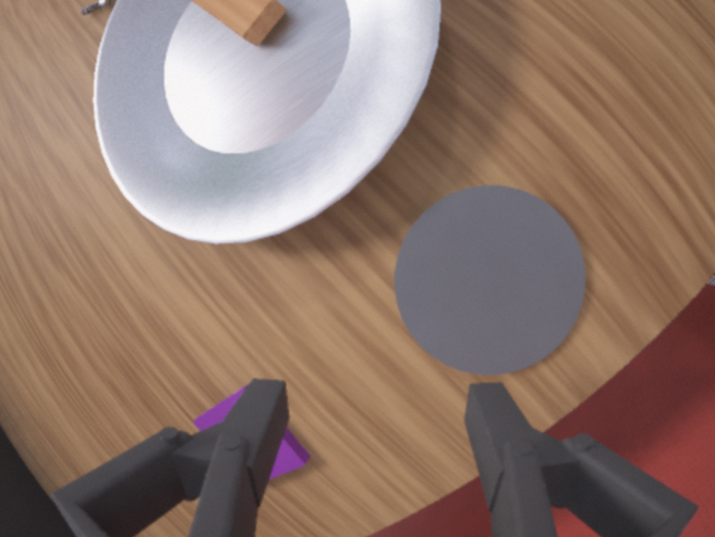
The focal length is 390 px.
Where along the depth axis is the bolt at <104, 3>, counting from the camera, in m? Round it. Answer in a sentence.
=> That's 0.19 m.
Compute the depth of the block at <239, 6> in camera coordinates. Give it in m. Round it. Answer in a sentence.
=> Its depth is about 0.16 m.
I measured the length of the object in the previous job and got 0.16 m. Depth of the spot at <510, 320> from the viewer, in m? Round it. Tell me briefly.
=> Depth: 0.16 m.
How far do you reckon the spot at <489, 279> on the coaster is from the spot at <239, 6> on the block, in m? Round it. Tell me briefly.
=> Roughly 0.17 m.
